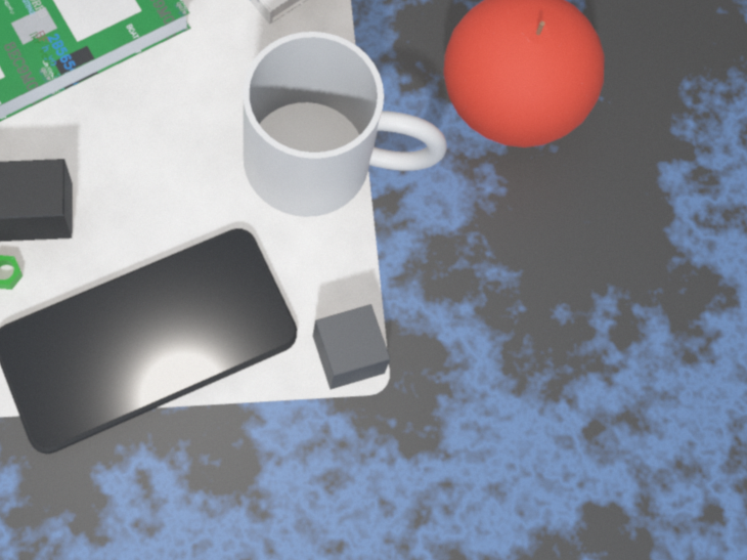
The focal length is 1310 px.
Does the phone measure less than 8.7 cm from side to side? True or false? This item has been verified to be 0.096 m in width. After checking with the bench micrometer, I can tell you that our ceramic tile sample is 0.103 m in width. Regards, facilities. False
